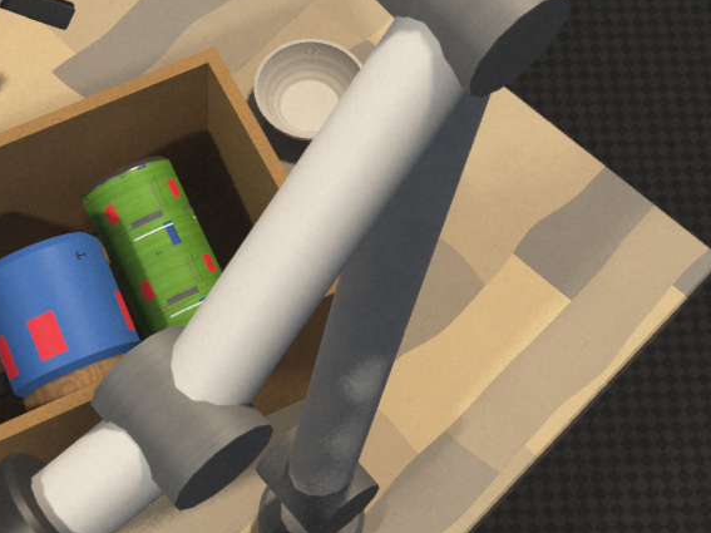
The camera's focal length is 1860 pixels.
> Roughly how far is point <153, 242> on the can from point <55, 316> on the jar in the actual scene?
Approximately 10.4 centimeters.
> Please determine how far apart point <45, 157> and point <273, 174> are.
Around 16.2 centimeters.
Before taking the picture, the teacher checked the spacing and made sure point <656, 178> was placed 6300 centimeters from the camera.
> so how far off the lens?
I think there's been a mix-up: it looks like 226.1 centimeters, not 6300 centimeters.
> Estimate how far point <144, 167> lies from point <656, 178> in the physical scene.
The distance is about 113.6 centimeters.
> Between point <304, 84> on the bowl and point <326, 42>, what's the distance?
They're about 3.9 centimeters apart.
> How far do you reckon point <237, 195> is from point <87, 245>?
About 17.8 centimeters.
